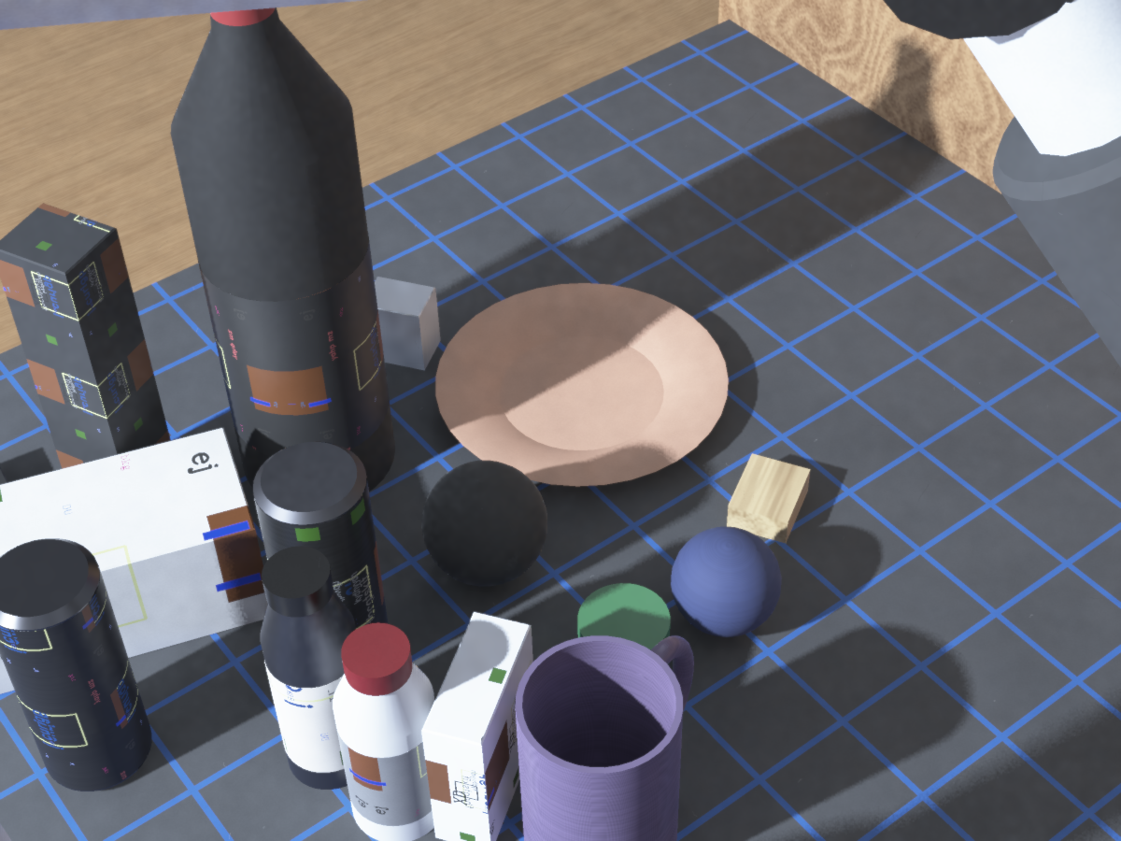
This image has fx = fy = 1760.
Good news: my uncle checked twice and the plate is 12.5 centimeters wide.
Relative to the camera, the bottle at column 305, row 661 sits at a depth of 57.5 centimeters.
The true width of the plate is 12.5 centimeters.
